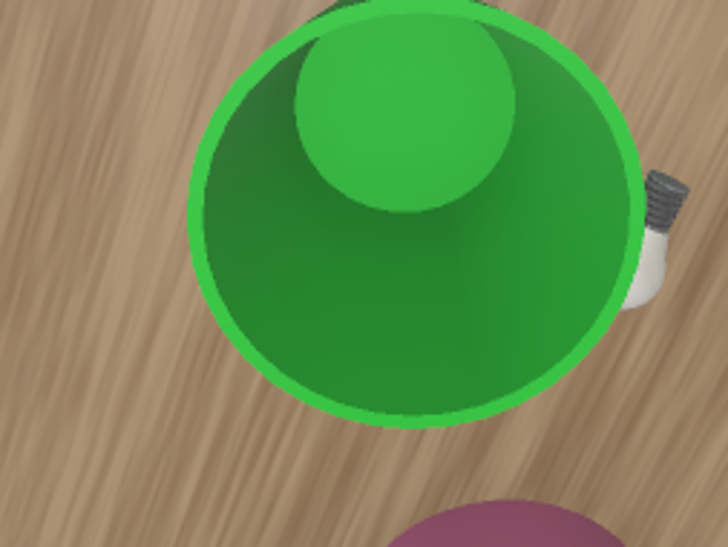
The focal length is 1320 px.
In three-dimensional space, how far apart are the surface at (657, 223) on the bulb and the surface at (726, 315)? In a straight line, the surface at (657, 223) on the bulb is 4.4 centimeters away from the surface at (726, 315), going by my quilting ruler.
4.4 centimeters
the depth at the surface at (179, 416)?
Approx. 36.9 centimeters
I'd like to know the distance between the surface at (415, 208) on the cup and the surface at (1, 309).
Approx. 11.5 centimeters
